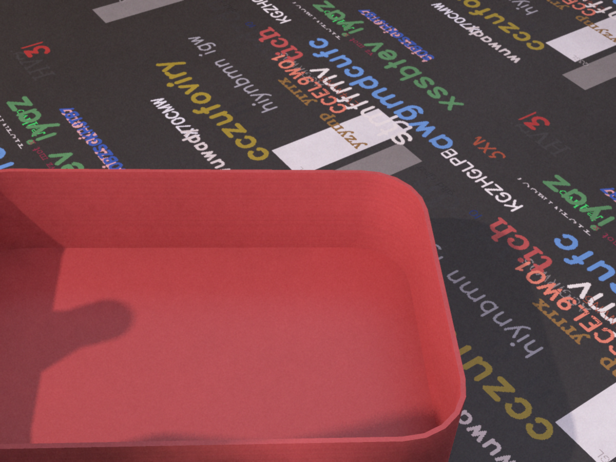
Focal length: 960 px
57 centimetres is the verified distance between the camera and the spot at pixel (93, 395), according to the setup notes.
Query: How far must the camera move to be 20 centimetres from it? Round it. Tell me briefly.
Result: That would be 37 centimetres.
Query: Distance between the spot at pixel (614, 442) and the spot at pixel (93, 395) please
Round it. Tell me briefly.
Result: Straight line: 31 centimetres.
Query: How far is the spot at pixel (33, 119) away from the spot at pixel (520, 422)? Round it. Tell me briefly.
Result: Straight line: 45 centimetres.
